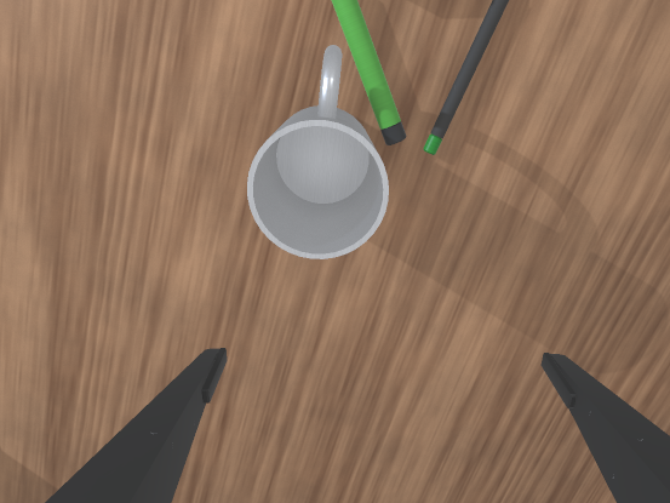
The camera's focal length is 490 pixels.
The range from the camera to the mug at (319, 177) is 36 centimetres.
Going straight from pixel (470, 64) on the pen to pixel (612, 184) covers 14.7 centimetres.
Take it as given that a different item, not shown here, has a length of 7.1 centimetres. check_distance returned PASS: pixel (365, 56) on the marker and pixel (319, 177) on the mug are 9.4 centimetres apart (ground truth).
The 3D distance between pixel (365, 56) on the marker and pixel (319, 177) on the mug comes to 9.4 centimetres.
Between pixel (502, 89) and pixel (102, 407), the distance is 44.4 centimetres.
